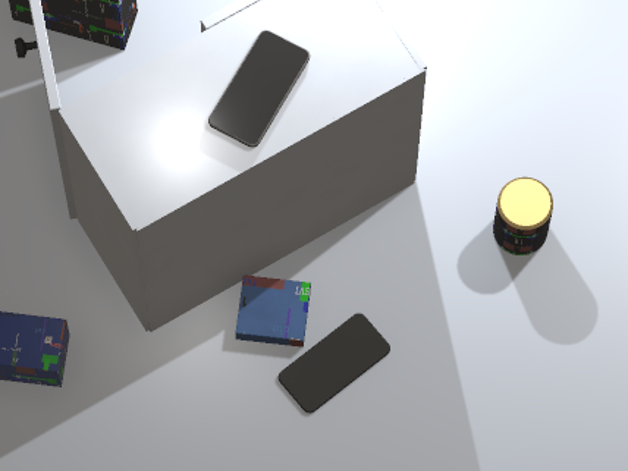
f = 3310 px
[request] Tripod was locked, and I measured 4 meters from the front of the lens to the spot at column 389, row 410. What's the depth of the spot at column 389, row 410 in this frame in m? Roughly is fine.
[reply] That's given as 4 meters.
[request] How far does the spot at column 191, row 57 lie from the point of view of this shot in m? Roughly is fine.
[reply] Depth: 3.8 meters.
